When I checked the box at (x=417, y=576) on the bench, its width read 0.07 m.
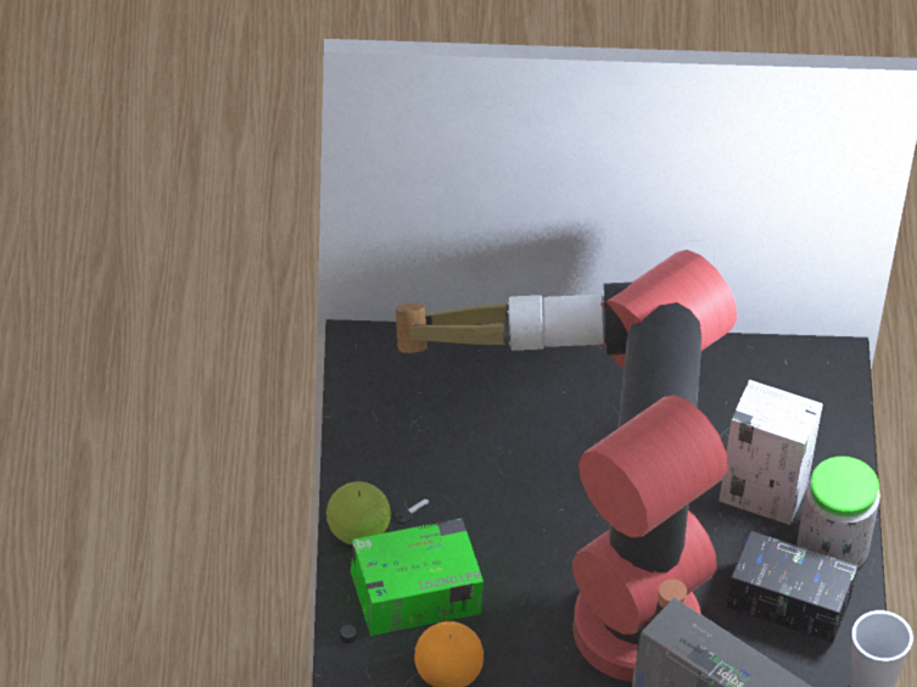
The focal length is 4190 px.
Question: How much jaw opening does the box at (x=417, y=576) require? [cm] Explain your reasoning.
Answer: Actual size = 7.0 cm (from the question)
Answer: 7.0 cm
